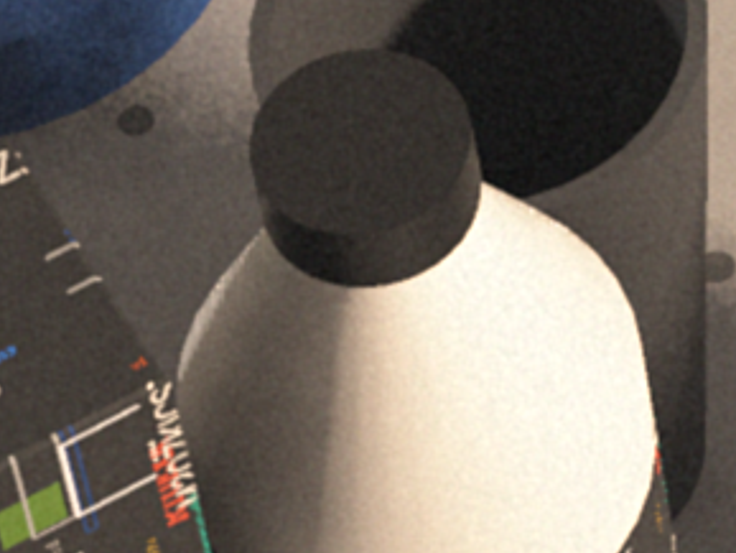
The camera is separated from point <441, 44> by 149 centimetres.
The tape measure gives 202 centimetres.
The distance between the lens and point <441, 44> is 202 centimetres.
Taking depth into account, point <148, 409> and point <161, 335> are 35 centimetres apart.
